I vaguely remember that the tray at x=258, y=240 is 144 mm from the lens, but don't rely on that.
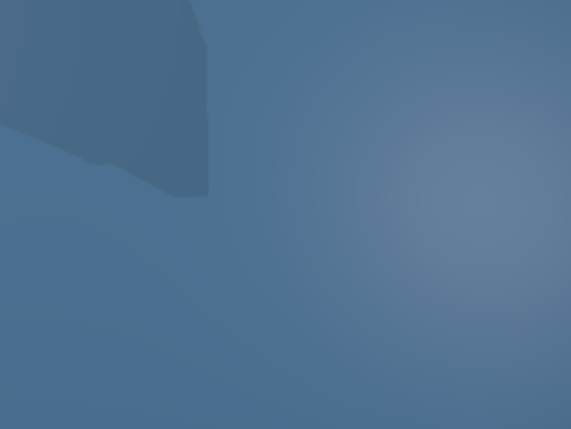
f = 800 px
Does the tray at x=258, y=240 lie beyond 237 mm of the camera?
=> No
